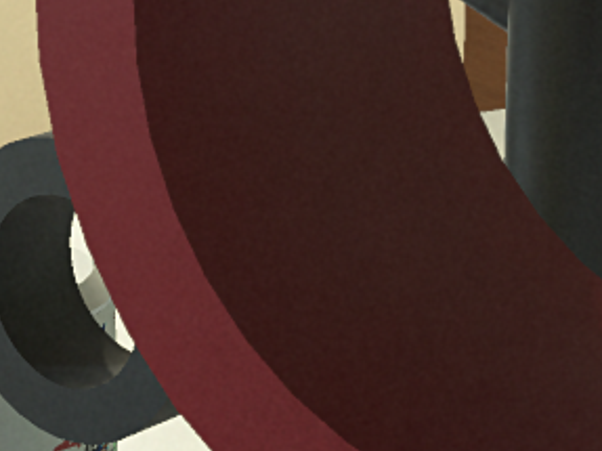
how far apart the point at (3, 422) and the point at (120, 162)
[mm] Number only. 280
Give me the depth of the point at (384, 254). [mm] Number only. 271
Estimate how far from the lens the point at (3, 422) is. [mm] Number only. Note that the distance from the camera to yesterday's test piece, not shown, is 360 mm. 531
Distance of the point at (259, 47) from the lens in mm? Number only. 266
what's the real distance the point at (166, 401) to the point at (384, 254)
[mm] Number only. 185
